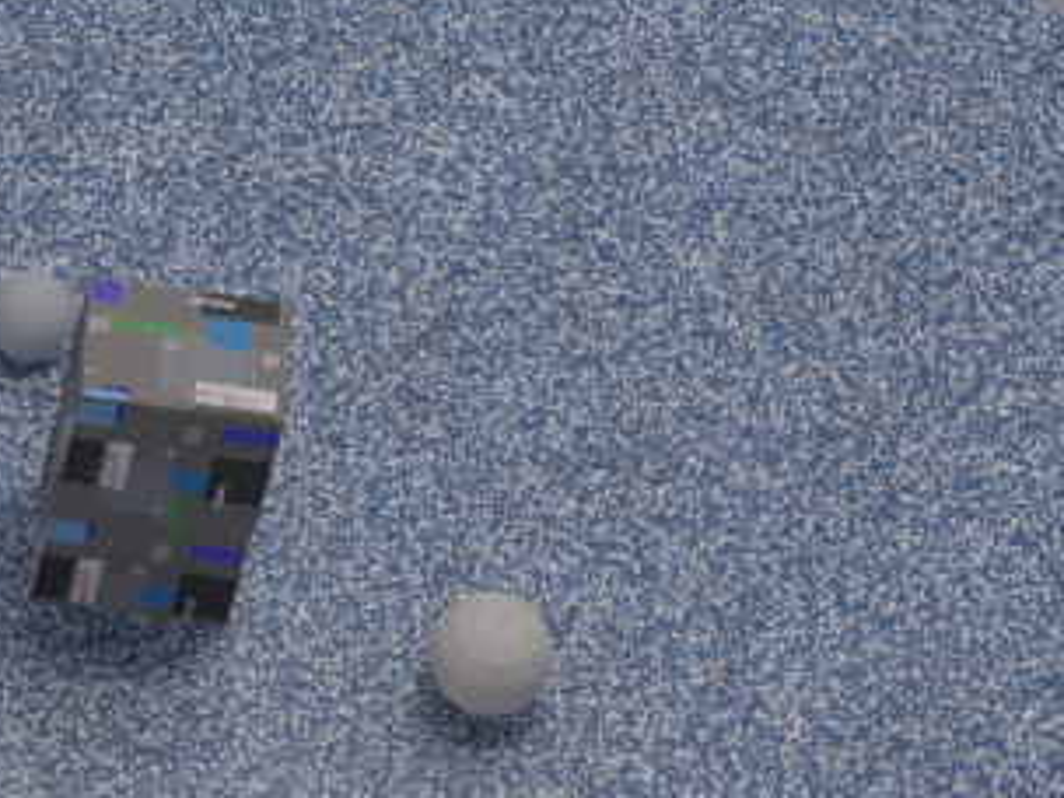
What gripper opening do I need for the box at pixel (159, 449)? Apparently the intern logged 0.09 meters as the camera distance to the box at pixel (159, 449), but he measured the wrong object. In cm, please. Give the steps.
Distance ≈ 281.8 cm
Opposite edges: (49, 437), (271, 466)
Apparent size = √((271 - 49)² + (466 - 437)²) = 224 px
Focal length ≈ 6330 px
Real size = distance · apparent size / focal length = 281.8 · 224 / 6330 = 10.0 cm
